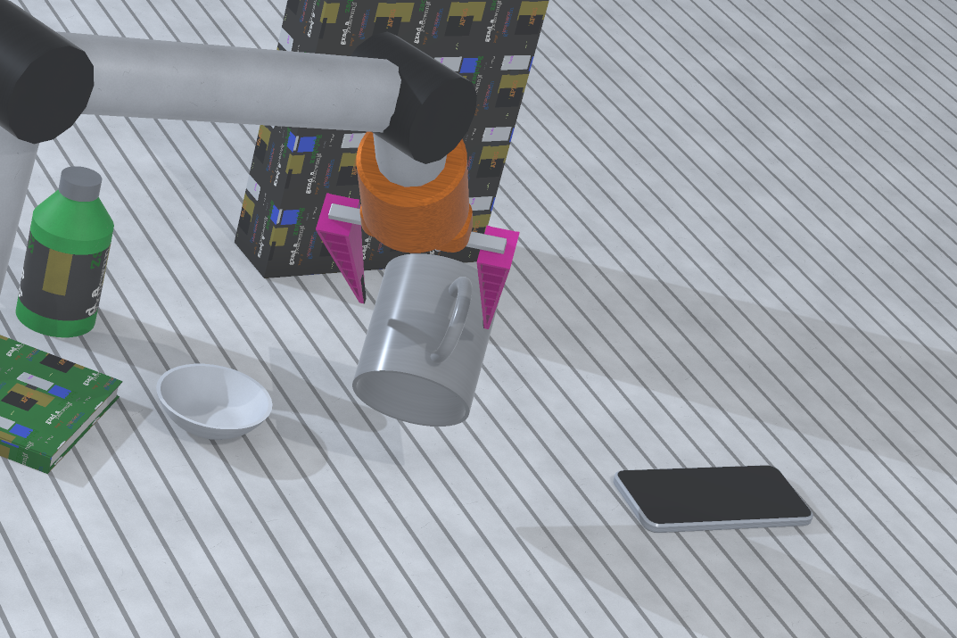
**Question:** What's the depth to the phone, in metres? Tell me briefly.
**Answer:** Around 1.95 meters.

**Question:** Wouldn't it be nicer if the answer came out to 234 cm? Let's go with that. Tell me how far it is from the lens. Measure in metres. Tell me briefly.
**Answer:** Around 1.95 meters.

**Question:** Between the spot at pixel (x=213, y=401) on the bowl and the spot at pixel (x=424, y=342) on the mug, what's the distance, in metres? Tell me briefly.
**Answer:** Somewhere around 0.2 meters.

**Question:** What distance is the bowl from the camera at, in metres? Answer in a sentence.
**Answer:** The depth is 1.9 meters.

